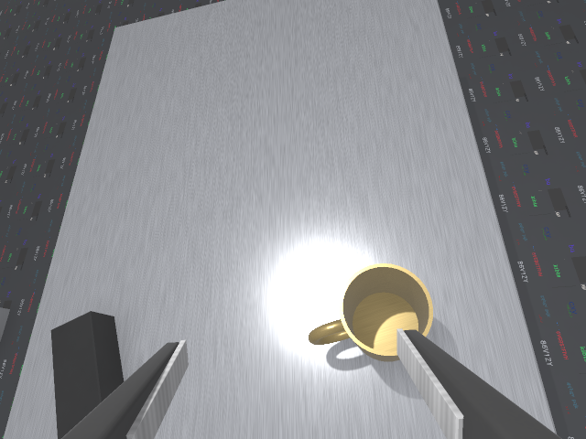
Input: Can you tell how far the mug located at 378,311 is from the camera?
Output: 37.9 centimetres, roughly.
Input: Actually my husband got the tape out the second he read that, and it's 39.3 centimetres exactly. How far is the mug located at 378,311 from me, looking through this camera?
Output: From what you told me, 39.3 centimetres.
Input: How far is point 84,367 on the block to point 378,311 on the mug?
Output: I get 33.4 centimetres.
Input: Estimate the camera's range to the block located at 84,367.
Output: 40.3 centimetres from the camera.
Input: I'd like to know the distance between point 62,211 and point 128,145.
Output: I get 123.9 centimetres.
